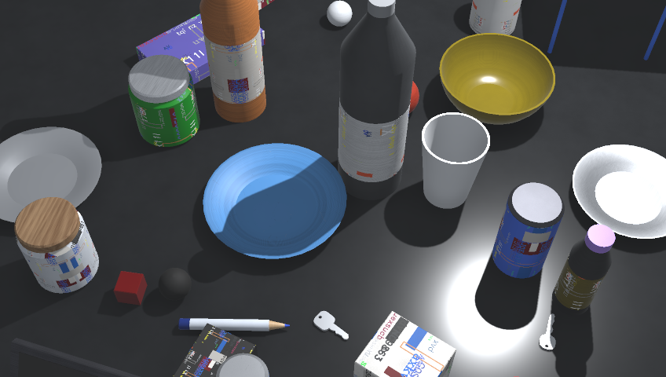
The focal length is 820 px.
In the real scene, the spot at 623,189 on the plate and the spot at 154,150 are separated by 654 mm, point to point.
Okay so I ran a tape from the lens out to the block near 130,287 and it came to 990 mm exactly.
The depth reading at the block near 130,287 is 990 mm.
